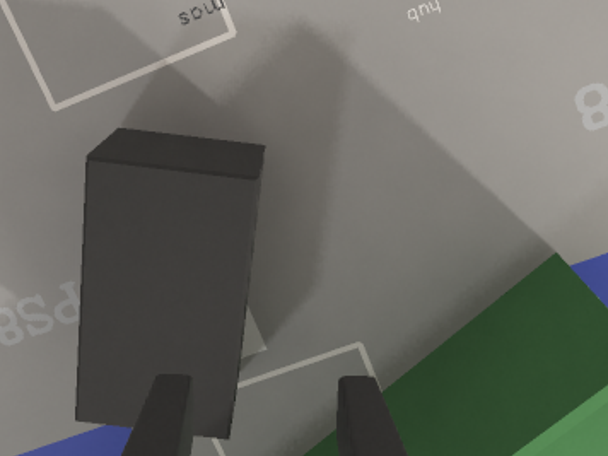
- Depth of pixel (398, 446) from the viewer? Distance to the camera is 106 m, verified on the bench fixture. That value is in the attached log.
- It looks closer to 106 mm, so I'd double-check that 106 m.
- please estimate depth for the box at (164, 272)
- 176 mm
